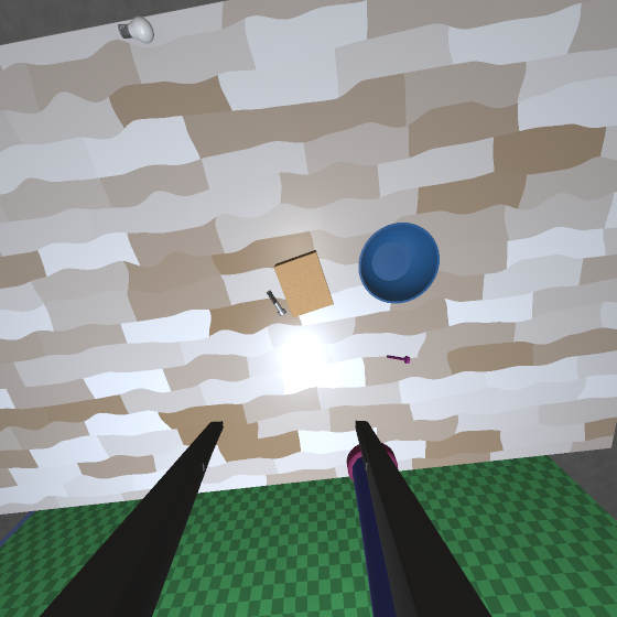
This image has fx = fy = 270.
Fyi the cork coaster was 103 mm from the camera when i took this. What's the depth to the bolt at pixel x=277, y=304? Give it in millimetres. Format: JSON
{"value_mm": 408}
